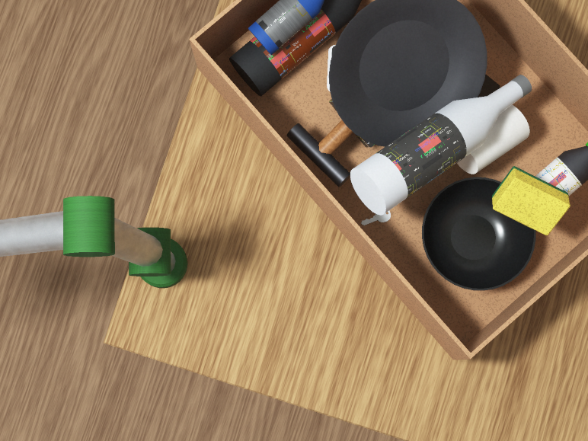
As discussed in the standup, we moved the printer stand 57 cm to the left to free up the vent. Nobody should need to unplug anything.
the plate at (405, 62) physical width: 23 cm
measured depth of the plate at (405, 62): 172 cm
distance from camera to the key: 185 cm
